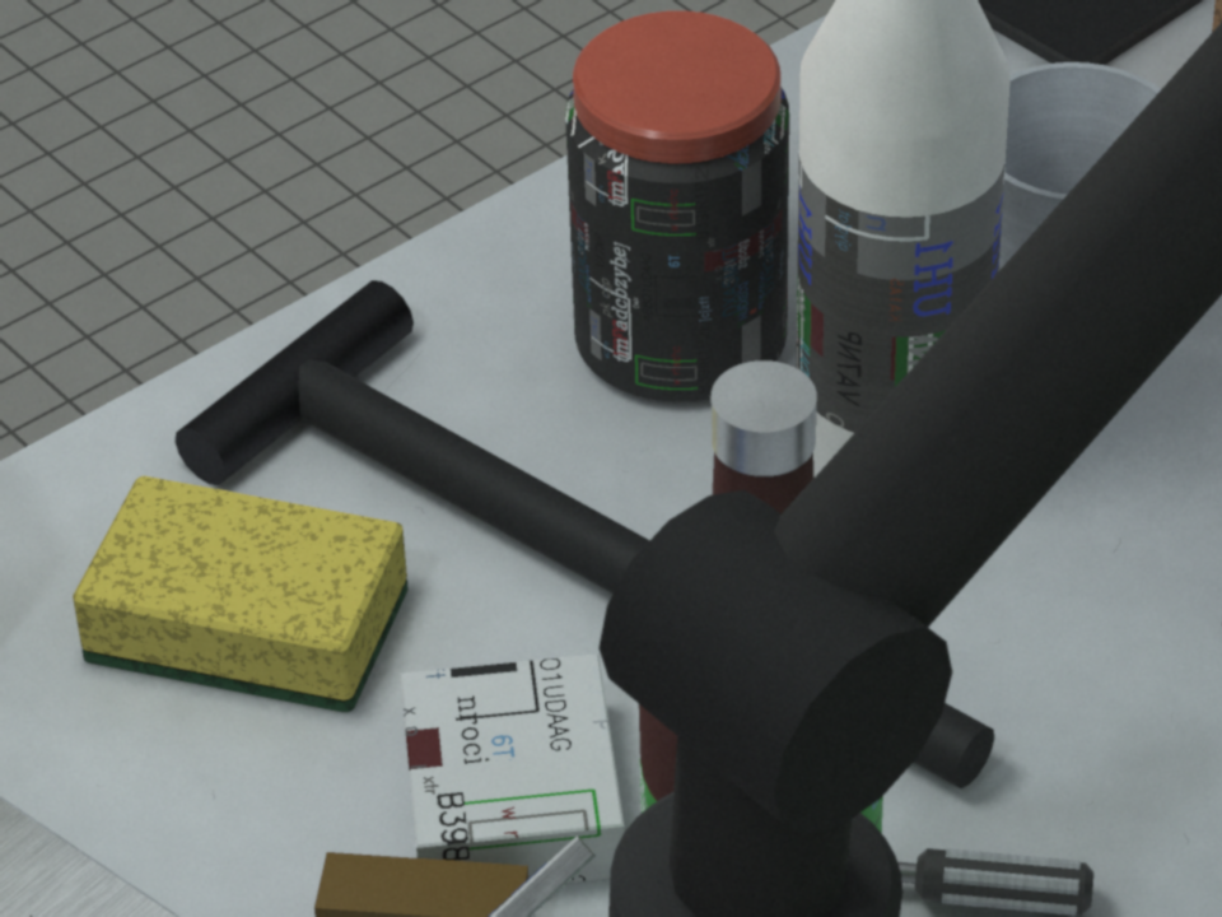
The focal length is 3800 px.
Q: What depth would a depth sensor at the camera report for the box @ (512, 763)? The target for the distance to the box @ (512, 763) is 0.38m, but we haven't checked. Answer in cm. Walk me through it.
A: True size ≈ 7.2 cm
Edges: (410, 785), (613, 765)
Size in pixels = √((613 - 410)² + (785 - 765)²) = 204 px
Distance from the camera = focal length · true size / size in pixels = 3800 · 7.2 / 204 = 134.1 cm
